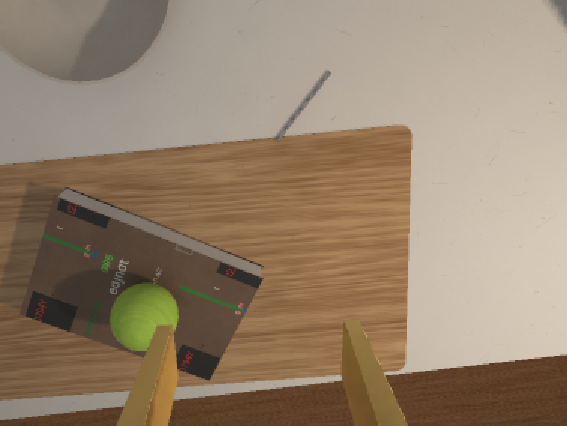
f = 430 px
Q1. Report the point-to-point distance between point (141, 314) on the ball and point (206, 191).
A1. 13.6 centimetres

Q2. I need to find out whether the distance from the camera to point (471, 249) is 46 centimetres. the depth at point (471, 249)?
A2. 48.8 centimetres

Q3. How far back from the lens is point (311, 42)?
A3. 39.4 centimetres

